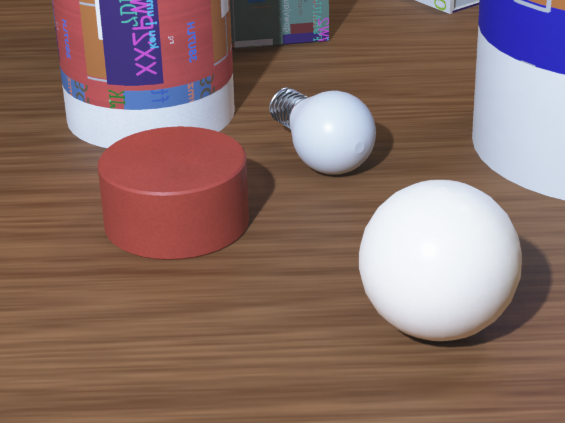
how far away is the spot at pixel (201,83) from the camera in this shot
409 mm.
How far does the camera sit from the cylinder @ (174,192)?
342 mm.
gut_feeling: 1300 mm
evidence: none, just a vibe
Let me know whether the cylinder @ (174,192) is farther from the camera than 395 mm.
No.
